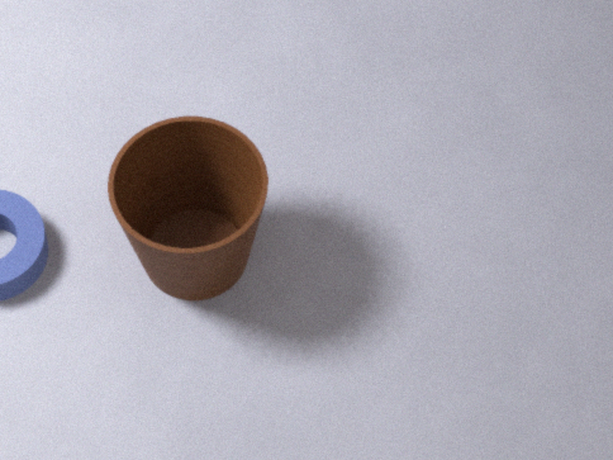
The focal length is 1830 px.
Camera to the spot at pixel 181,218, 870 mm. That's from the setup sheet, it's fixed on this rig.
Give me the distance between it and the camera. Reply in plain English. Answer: The distance from the camera to the spot at pixel 181,218 is 870 mm.
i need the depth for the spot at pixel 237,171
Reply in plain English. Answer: The spot at pixel 237,171 sits 838 mm from the camera.
